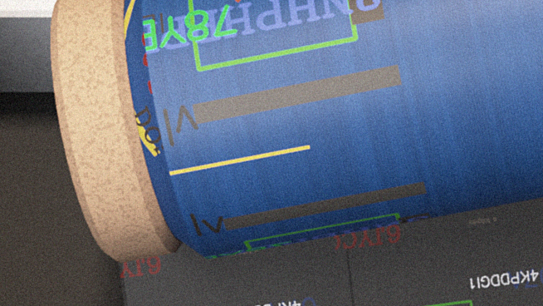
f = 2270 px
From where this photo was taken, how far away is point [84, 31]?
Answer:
0.447 metres
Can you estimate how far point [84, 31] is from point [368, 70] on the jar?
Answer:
0.058 metres
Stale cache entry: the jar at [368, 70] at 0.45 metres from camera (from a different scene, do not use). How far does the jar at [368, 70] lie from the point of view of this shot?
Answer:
0.432 metres
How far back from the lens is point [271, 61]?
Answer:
0.434 metres
